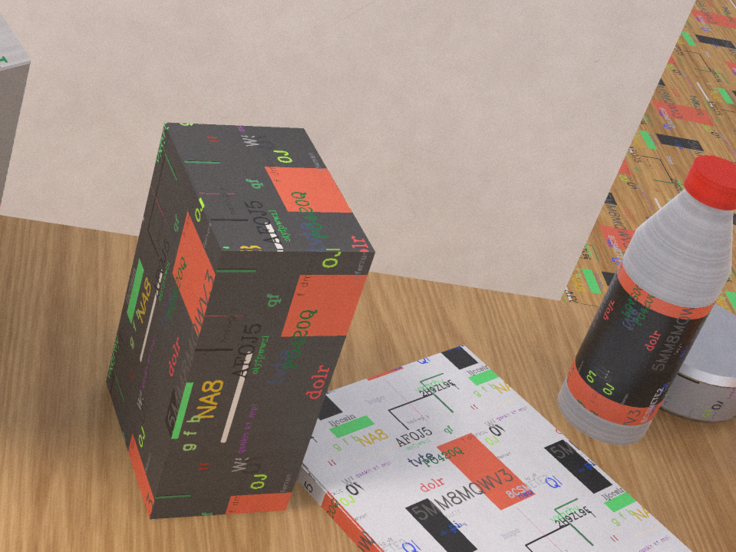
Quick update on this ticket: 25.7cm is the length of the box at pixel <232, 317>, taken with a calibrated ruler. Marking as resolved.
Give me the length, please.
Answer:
25.7cm
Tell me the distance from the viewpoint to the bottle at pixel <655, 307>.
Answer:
101.9cm
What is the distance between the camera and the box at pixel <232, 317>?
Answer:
82.6cm
